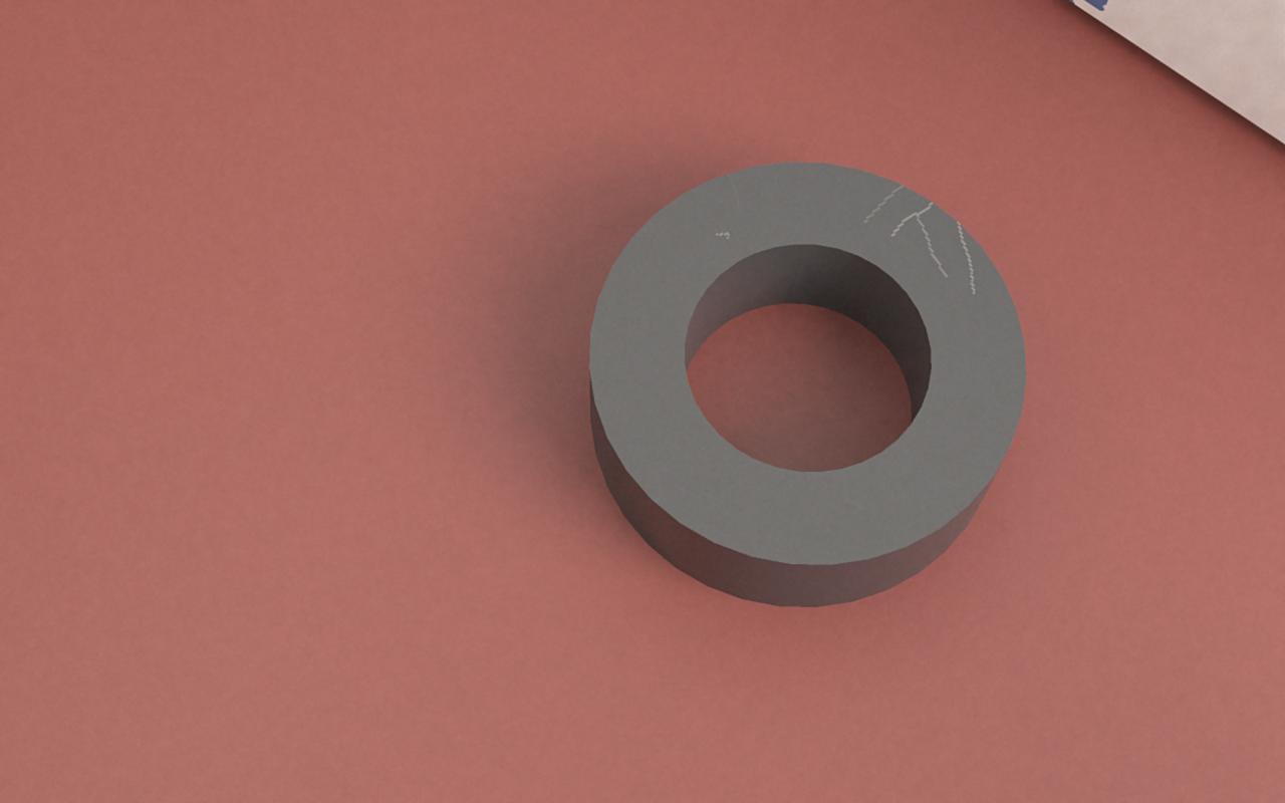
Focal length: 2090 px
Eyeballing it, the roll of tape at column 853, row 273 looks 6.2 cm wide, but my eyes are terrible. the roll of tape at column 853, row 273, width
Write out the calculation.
Distance from the camera ≈ 26.8 cm
Opposite edges: (589, 384), (1025, 384)
Apparent size = 1025 - 589 = 436 px
True size = distance from the camera × apparent size / focal length = 26.8 × 436 / 2090 = 5.6 cm
